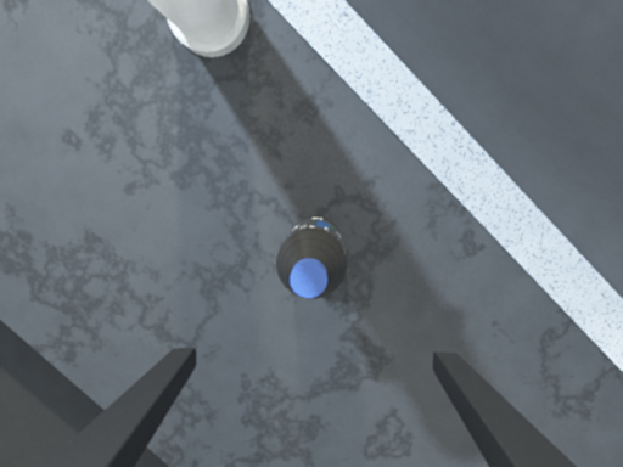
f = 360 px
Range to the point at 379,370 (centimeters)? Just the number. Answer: 46.8
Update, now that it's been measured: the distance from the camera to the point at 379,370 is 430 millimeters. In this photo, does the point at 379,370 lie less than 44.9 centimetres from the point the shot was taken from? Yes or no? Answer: Yes
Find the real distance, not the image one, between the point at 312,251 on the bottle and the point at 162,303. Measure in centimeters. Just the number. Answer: 24.2
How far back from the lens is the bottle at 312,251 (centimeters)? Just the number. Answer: 28.3
